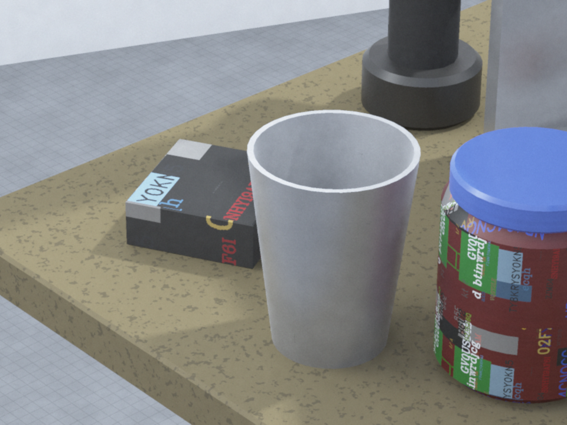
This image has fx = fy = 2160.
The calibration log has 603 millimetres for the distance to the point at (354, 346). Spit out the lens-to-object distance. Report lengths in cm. 60.3 cm
